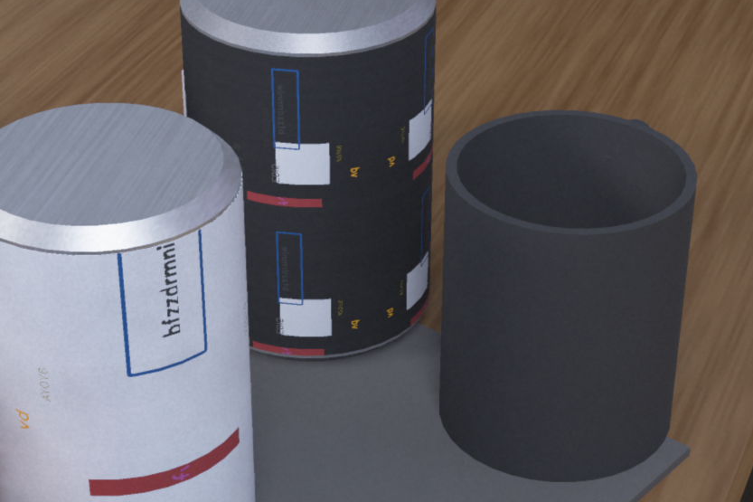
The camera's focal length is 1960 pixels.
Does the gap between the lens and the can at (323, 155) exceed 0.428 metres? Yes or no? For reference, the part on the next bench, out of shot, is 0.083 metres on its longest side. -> yes
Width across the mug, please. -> 0.067 metres
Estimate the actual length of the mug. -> 0.106 metres
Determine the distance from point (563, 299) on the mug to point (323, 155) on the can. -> 0.086 metres
